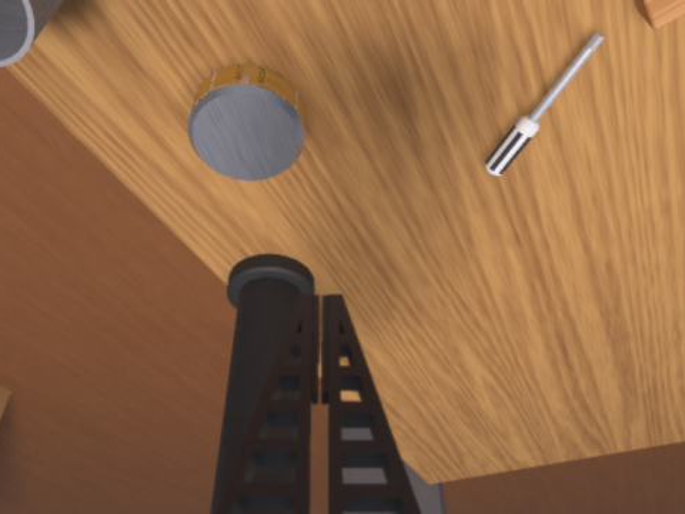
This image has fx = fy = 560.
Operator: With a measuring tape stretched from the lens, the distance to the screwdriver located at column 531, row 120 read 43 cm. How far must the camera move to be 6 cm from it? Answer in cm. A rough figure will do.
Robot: 37 cm
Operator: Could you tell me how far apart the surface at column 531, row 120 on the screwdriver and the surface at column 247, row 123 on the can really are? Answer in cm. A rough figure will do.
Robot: 21 cm
